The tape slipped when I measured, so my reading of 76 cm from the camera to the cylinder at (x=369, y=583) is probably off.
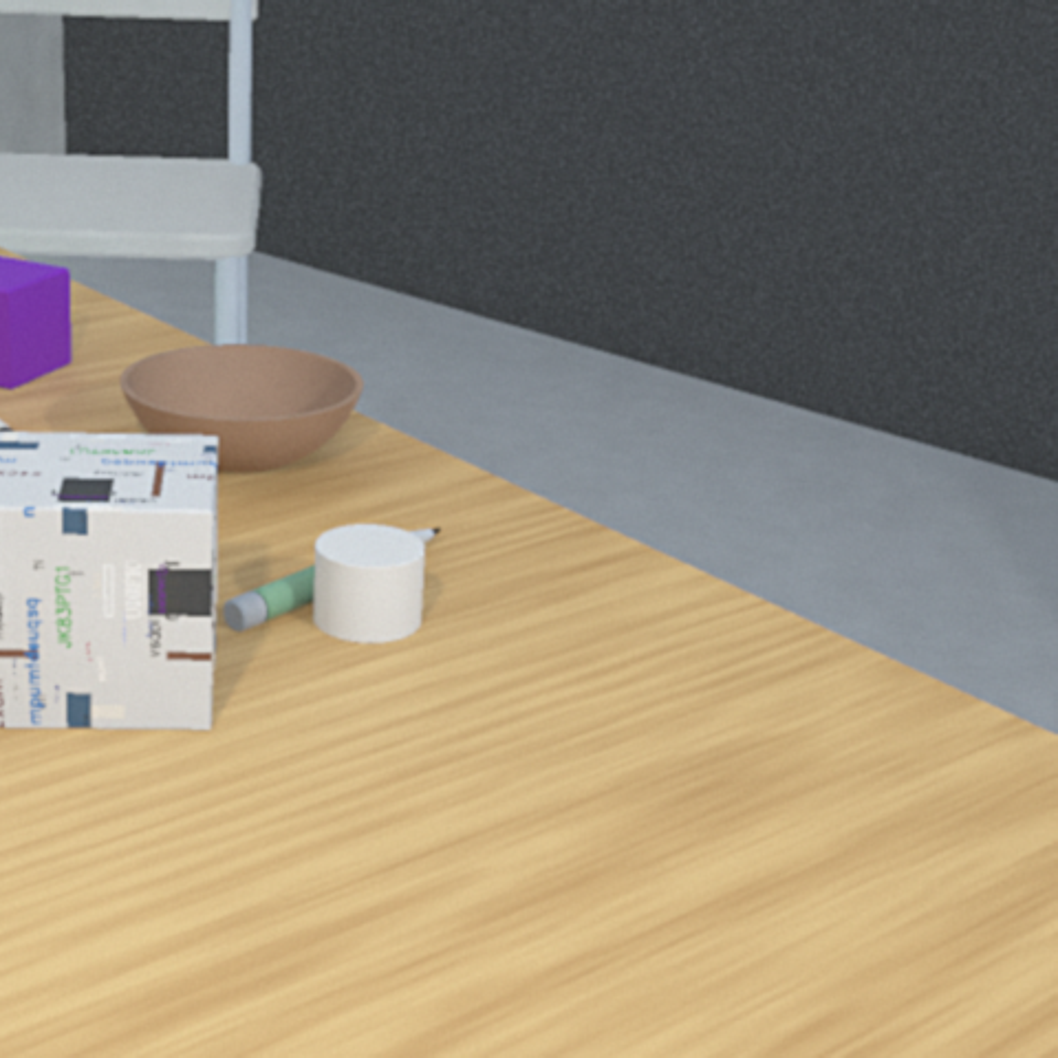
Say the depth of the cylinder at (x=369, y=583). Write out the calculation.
Physical size ≈ 3.6 cm
Opposite edges: (316, 581), (422, 586)
Size in the image = sqrt((422 - 316)^2 + (586 - 581)^2) = 106 px
Focal length ≈ 1950 px
Depth = focal length * physical size / size in the image = 1950 * 3.6 / 106 = 66.2 cm
